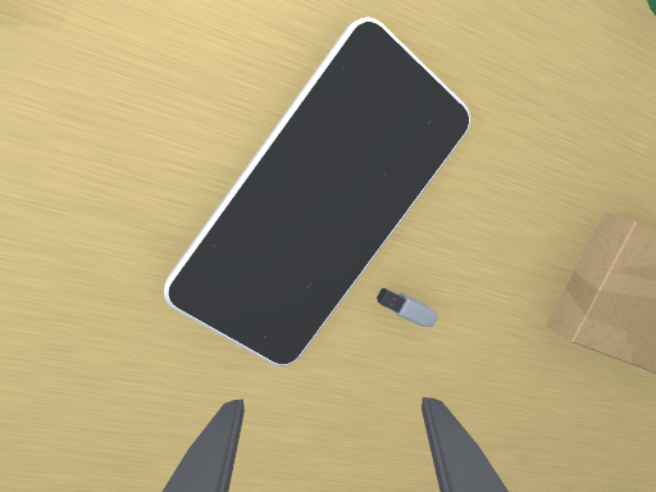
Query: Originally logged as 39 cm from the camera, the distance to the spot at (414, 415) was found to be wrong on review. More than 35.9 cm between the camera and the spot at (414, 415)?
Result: no
